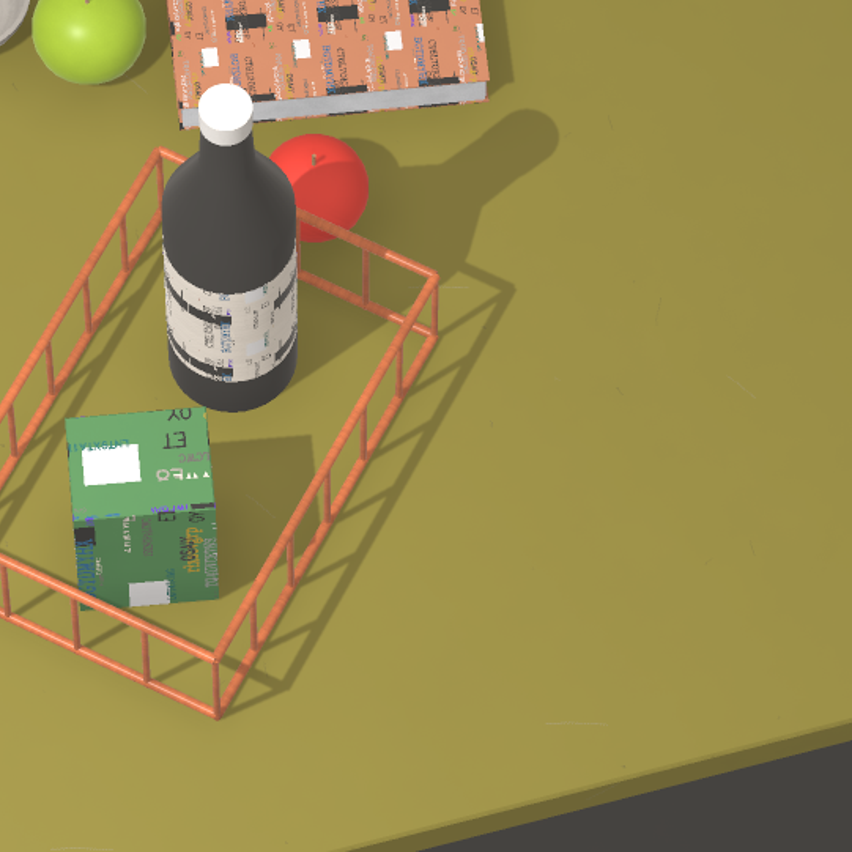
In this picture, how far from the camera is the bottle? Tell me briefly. 4.08 meters from the camera.
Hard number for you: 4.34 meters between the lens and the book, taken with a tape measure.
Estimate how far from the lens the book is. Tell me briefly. 4.34 meters from the camera.
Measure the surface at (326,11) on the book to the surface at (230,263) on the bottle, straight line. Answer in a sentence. It comes to 0.31 meters.
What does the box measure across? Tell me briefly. 0.08 meters
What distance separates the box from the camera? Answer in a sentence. The camera is 4.08 meters from the box.
